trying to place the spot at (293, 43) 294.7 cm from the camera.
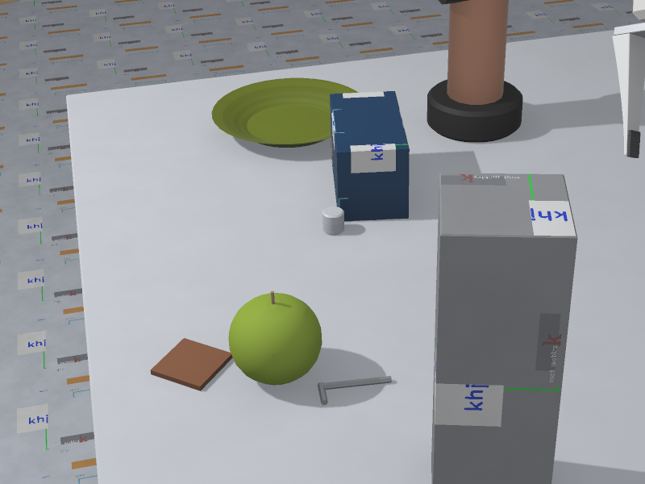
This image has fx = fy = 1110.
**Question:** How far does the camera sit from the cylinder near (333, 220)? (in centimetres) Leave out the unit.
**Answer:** 99.5

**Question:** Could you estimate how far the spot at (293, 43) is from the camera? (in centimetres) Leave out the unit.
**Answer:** 372.1

